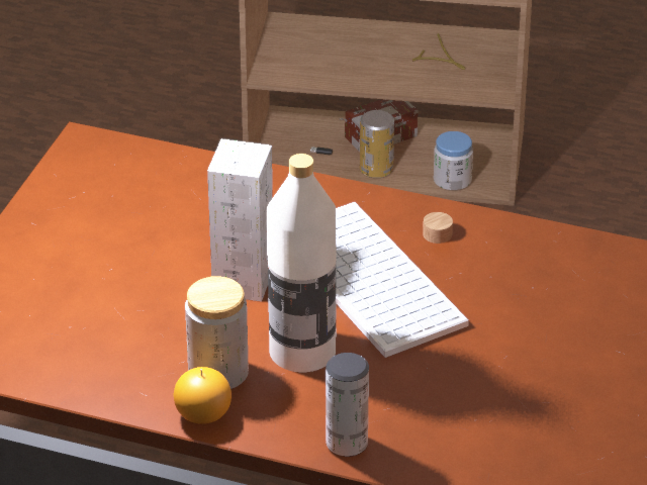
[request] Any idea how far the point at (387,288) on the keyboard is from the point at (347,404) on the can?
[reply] 0.33 meters.
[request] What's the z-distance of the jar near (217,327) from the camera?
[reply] 2.98 meters.
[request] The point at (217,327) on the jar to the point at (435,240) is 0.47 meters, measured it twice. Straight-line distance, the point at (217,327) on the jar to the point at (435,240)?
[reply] 0.47 meters.
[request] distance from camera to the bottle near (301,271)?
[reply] 3.16 meters.
